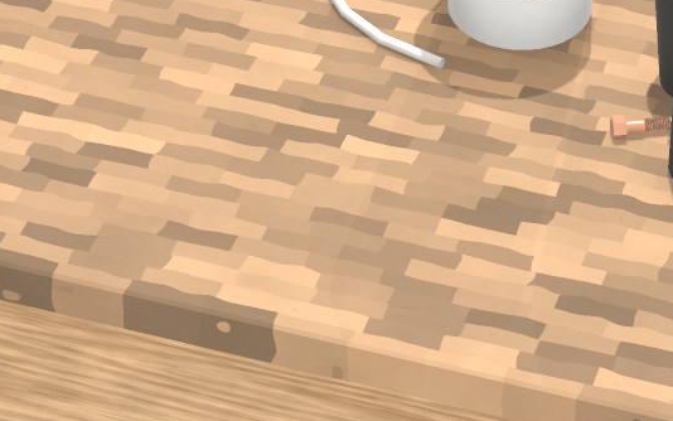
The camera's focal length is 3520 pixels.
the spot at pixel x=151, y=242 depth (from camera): 1.98 meters
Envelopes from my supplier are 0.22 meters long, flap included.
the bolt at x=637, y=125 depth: 2.04 meters
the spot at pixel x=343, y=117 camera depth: 2.06 meters
